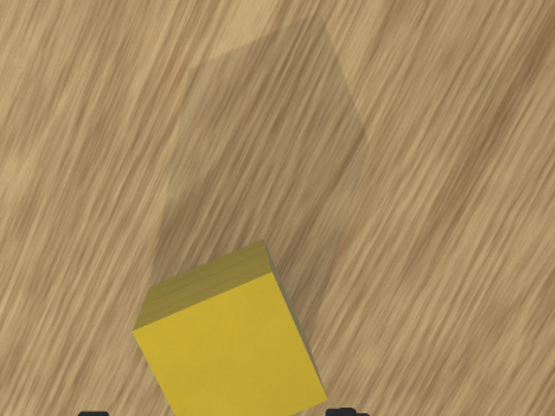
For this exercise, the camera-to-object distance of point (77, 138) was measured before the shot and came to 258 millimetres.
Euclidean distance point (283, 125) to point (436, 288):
98 millimetres
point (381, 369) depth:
286 millimetres
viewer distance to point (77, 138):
258 millimetres
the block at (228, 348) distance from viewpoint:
223 millimetres
